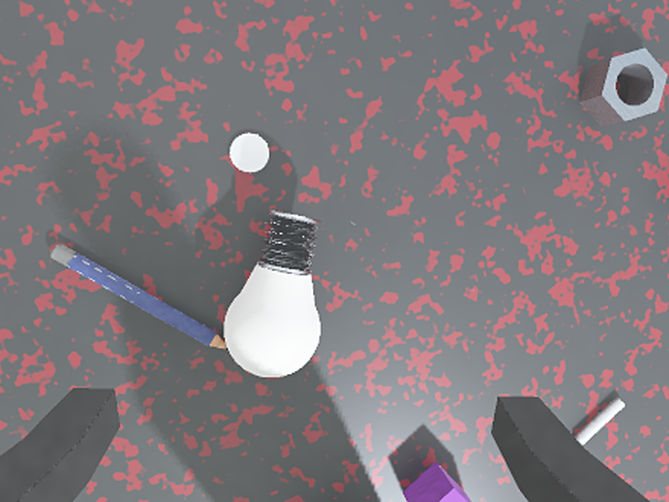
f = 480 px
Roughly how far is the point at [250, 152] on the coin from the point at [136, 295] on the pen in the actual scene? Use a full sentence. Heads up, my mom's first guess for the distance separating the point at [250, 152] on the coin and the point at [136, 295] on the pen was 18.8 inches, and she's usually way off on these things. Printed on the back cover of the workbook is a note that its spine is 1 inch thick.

The direct distance between the point at [250, 152] on the coin and the point at [136, 295] on the pen works out to 3.5 inches.

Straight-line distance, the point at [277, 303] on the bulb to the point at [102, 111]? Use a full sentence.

The distance from the point at [277, 303] on the bulb to the point at [102, 111] is 5 inches.

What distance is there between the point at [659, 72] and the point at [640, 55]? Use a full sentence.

The Euclidean distance from the point at [659, 72] to the point at [640, 55] measures 0.5 inches.

